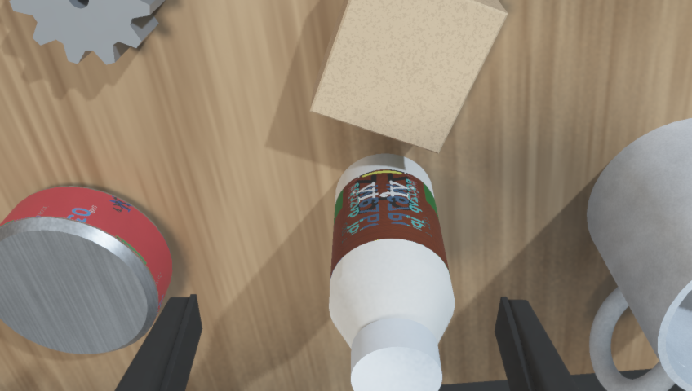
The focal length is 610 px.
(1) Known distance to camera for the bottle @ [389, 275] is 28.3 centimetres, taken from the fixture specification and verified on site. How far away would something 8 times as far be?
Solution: It works out to 226.4 centimetres.
